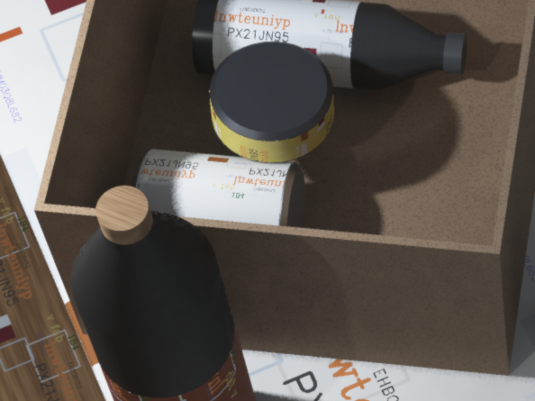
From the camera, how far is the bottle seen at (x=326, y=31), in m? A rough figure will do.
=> Approximately 1.8 metres.
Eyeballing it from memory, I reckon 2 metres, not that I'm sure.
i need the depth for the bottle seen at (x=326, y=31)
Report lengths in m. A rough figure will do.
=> 1.8 metres, roughly.
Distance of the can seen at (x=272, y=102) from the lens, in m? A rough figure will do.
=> I'd say 1.7 metres.
